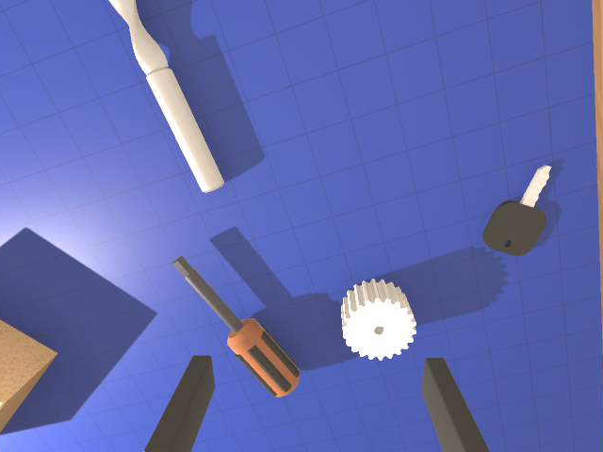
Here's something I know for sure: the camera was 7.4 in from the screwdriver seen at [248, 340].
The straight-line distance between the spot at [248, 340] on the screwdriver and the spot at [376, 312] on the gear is 2.8 in.
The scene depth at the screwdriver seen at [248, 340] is 7.4 in.
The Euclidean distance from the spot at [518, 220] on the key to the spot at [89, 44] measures 8.9 in.
